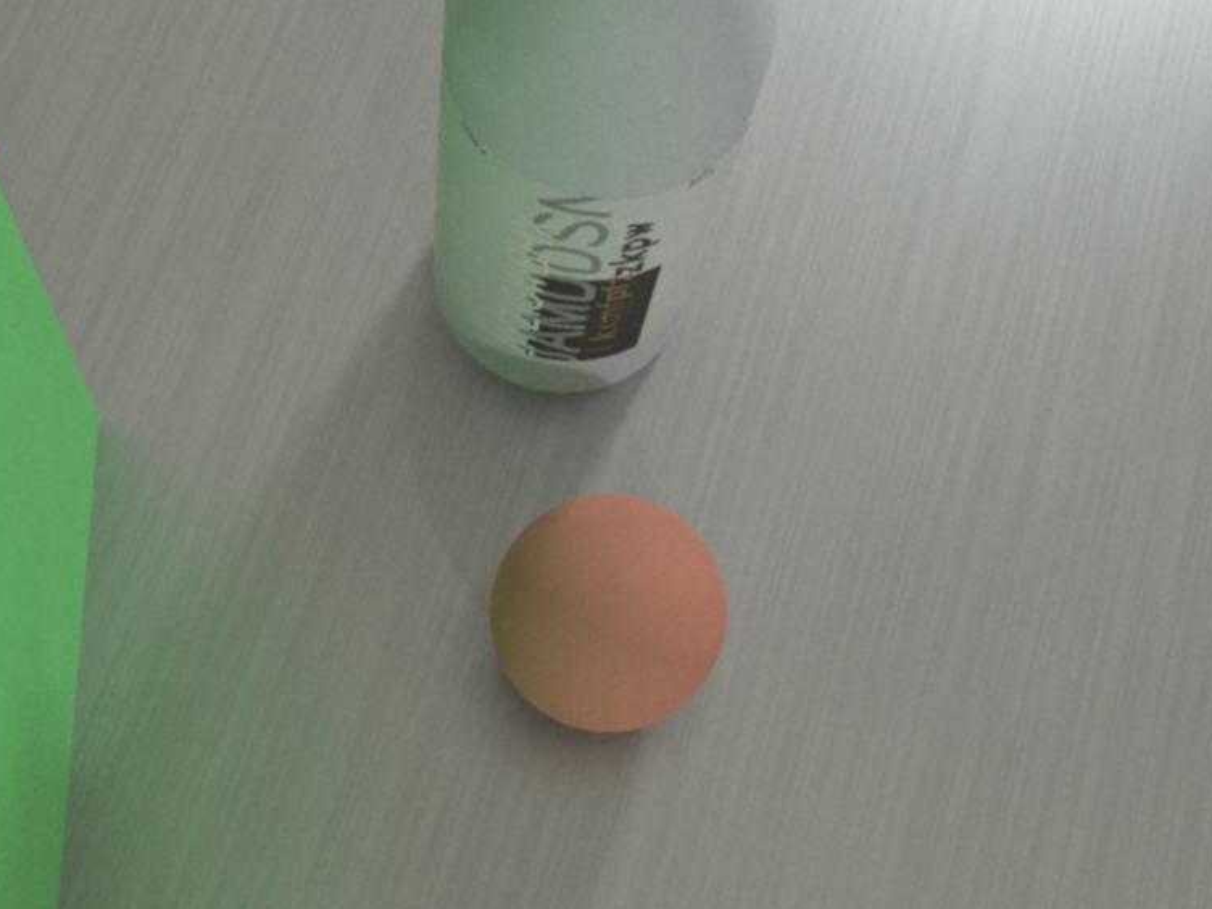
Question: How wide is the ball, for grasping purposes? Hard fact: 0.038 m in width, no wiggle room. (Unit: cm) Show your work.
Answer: Real span = 3.8 cm, as given
No estimate is needed, so the answer is 3.8 cm.
